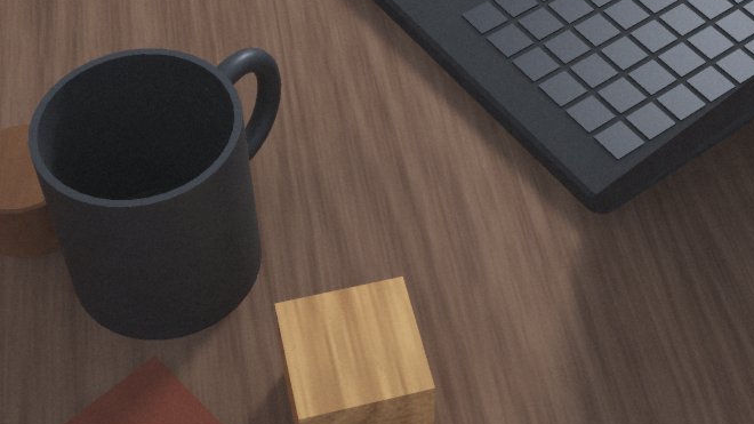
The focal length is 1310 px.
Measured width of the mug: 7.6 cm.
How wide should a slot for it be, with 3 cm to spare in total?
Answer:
10.6 cm
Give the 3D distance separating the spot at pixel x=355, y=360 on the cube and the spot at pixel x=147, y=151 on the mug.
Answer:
about 14.3 cm
